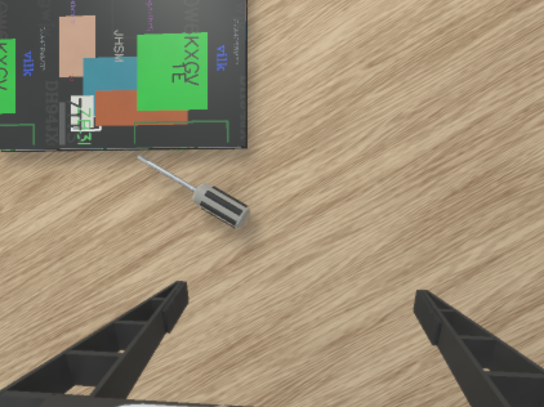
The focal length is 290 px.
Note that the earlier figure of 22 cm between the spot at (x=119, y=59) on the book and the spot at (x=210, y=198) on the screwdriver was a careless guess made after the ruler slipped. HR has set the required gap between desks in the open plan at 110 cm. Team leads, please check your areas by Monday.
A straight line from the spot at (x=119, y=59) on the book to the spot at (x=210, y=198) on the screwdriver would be 16 cm long.
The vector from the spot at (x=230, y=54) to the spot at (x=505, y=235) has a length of 30 cm.
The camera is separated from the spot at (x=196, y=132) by 27 cm.
